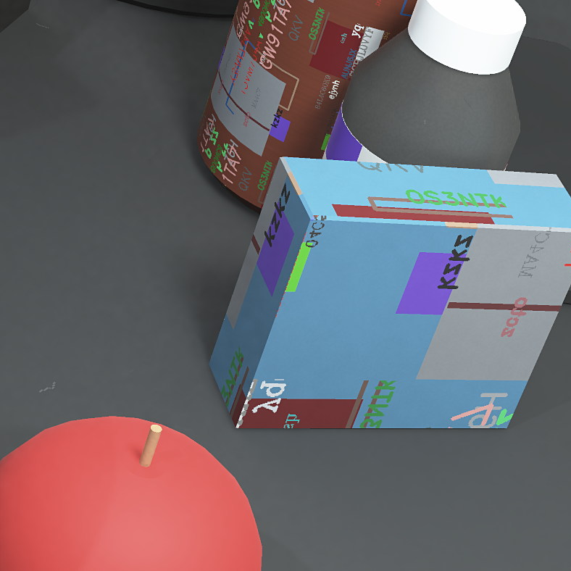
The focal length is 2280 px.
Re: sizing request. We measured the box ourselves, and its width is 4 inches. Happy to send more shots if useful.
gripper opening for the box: 4 inches
